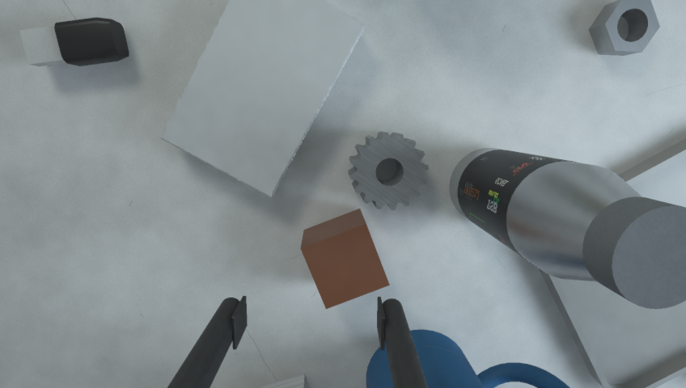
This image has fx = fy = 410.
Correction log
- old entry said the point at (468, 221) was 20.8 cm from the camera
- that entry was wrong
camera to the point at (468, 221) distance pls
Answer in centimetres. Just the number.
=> 23.9
